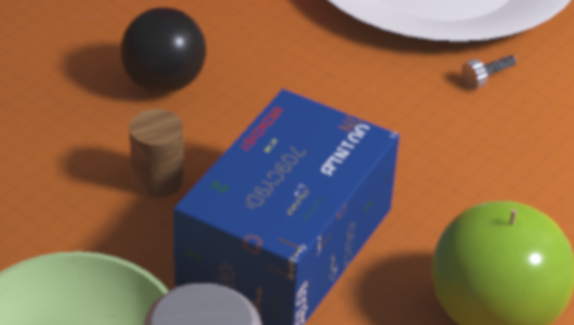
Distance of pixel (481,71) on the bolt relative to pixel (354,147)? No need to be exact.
6 inches.
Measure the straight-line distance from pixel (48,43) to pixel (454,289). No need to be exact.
14 inches.
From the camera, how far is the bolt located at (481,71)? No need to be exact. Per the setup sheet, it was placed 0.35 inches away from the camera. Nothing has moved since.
0.35 inches can't be right. It looks like about 40 inches.
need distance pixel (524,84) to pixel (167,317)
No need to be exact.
17 inches.
